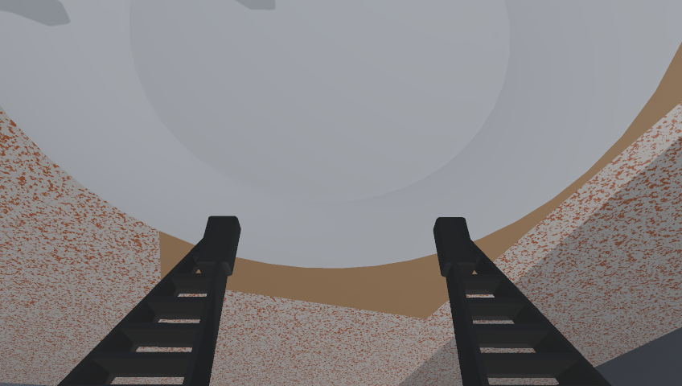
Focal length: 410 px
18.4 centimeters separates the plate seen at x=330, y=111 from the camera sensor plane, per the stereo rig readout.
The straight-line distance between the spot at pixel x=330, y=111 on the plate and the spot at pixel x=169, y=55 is 7 centimeters.
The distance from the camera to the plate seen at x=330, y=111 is 18.4 centimeters.
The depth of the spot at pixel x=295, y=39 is 15.8 centimeters.
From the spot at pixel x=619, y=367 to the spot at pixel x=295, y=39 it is 68.7 centimeters.
